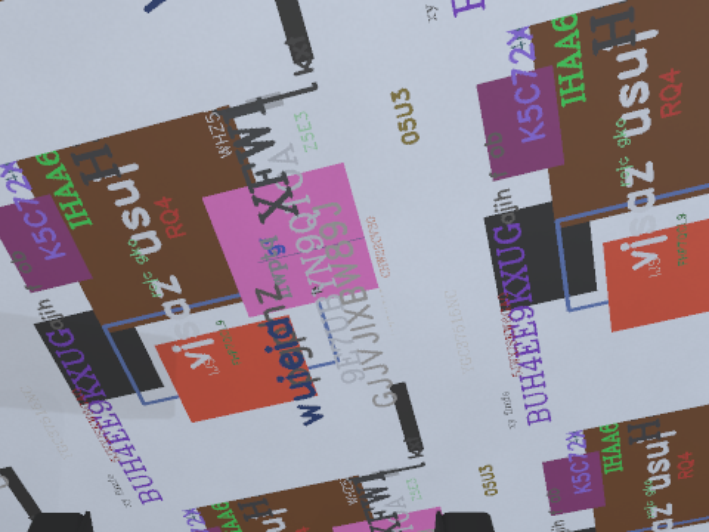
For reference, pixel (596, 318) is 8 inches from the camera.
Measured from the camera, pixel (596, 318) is 8 inches away.
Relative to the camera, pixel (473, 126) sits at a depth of 7 inches.
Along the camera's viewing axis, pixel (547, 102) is 7 inches out.
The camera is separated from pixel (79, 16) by 6 inches.
